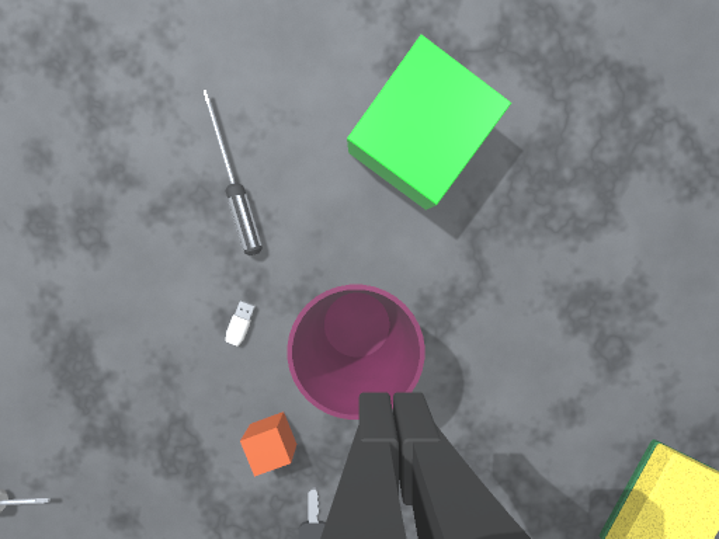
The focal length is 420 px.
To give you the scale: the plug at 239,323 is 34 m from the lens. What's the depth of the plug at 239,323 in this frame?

I think there's been a mix-up: it looks like 0.33 m, not 34 m.

